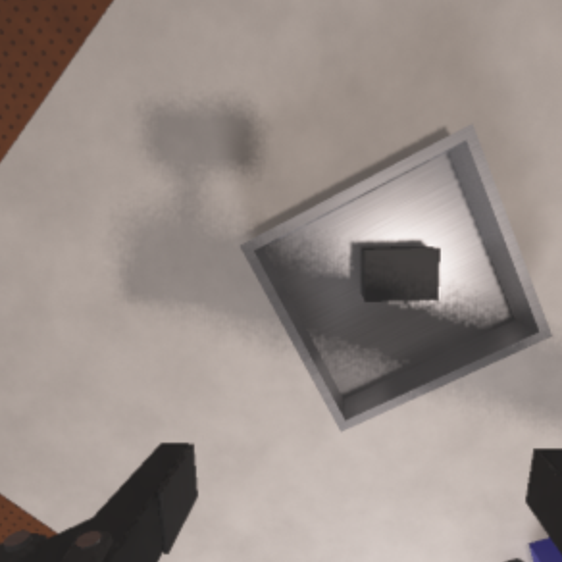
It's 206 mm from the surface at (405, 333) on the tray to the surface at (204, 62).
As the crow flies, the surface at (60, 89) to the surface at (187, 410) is 216 mm.
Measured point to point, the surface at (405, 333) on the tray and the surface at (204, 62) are 206 mm apart.
